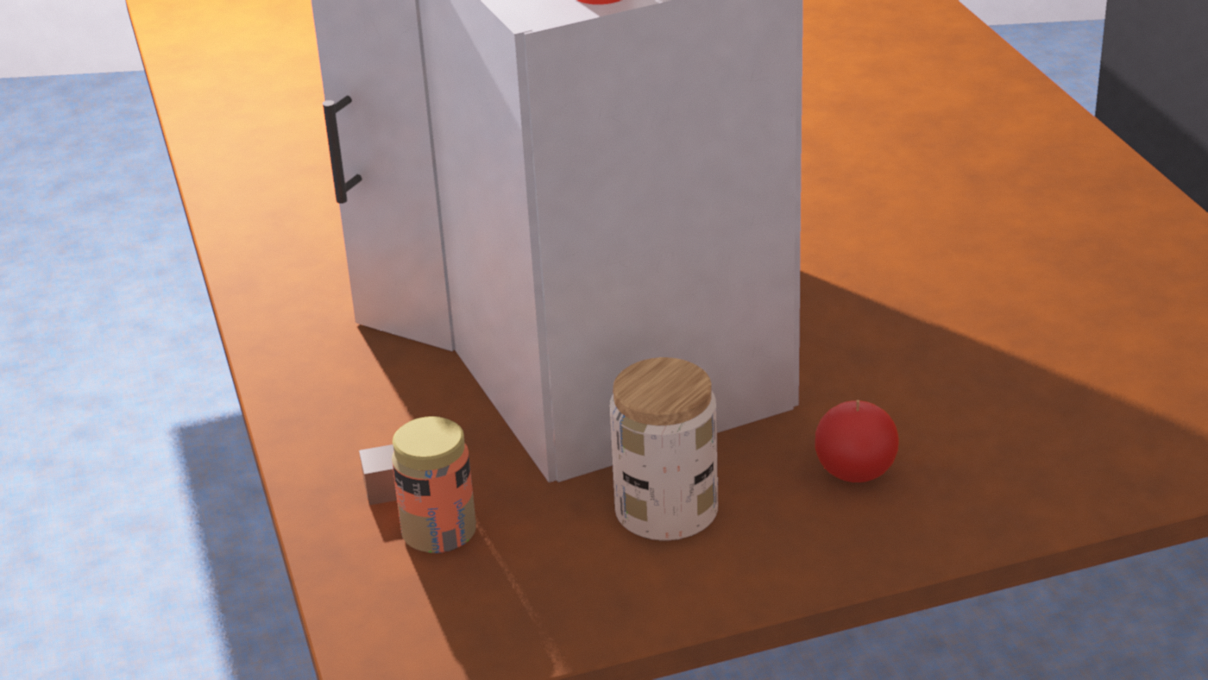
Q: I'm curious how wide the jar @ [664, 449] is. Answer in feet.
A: 0.3 ft.
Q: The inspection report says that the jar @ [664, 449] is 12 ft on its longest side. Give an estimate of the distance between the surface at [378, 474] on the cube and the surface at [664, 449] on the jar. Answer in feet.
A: 0.9 ft.
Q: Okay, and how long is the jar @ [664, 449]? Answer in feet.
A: I think there's been a mix-up: it looks like 0.5 ft, not 12 ft.
